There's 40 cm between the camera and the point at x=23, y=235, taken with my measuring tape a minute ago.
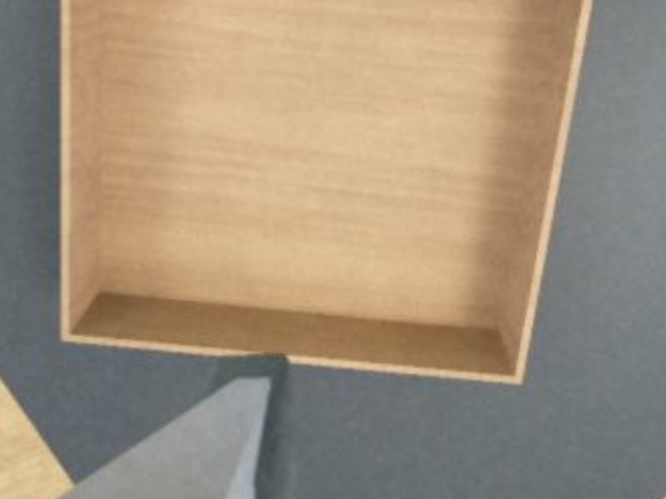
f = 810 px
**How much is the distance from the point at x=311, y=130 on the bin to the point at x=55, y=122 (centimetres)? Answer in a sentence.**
A straight line from the point at x=311, y=130 on the bin to the point at x=55, y=122 would be 12 cm long.

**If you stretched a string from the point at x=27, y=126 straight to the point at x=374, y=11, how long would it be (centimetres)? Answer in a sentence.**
Between the point at x=27, y=126 and the point at x=374, y=11, the distance is 17.1 cm.

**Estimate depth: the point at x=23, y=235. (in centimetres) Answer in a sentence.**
The camera is separated from the point at x=23, y=235 by 40 cm.

